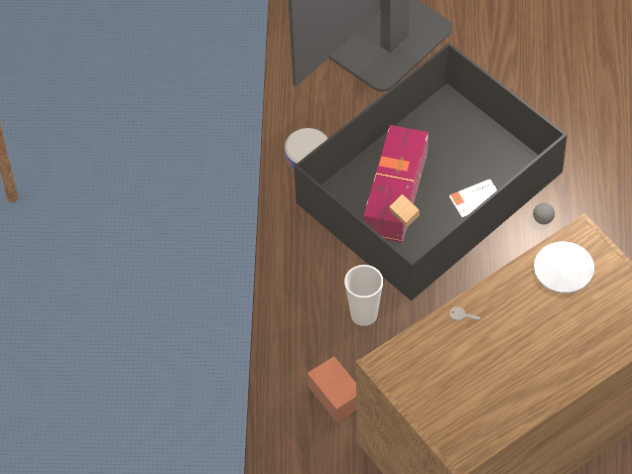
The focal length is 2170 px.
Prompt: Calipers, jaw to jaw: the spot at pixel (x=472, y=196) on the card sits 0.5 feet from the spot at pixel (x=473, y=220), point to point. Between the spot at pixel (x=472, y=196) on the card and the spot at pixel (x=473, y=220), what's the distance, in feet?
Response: 0.5

